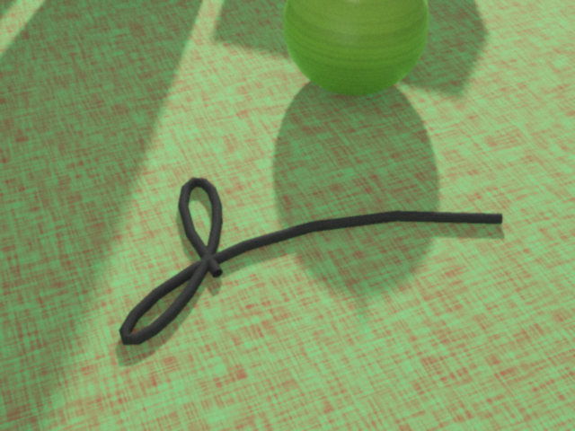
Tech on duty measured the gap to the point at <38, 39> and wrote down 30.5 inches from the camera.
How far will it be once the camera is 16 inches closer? That would be 14.5 inches.
